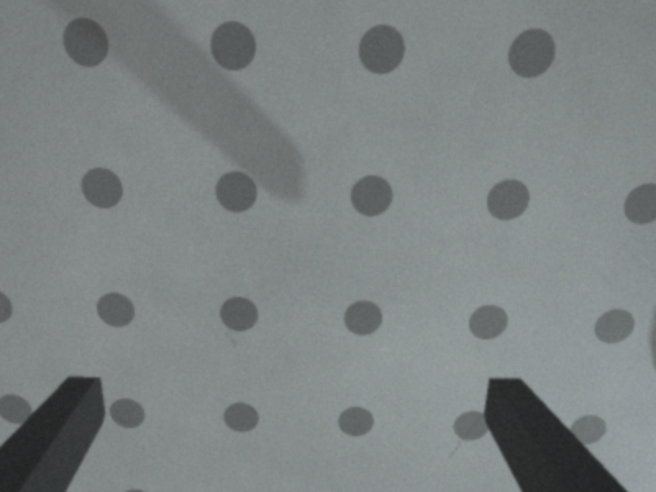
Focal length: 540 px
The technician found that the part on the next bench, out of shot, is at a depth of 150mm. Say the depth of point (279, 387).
Somewhere near 156mm.

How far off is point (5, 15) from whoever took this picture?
It's 123mm away.

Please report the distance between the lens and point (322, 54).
128mm or so.

